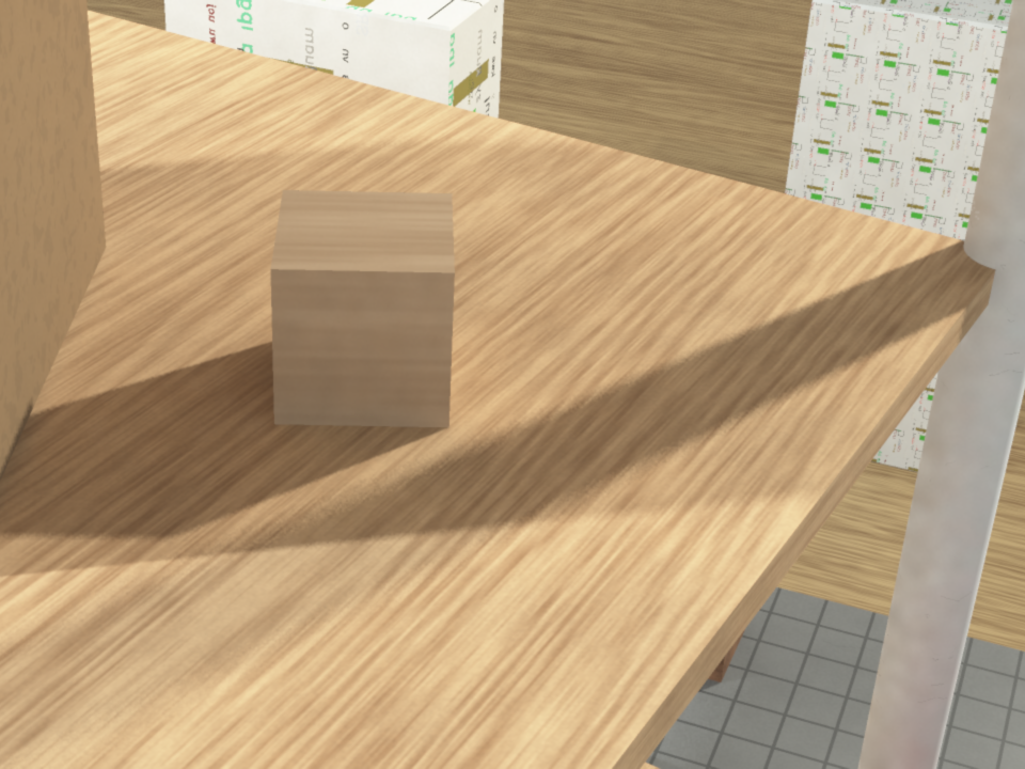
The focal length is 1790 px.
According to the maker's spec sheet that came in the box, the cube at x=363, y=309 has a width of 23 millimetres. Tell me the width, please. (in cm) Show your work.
Physical size ≈ 2.3 cm (as stated)
Answer: 2.3 cm
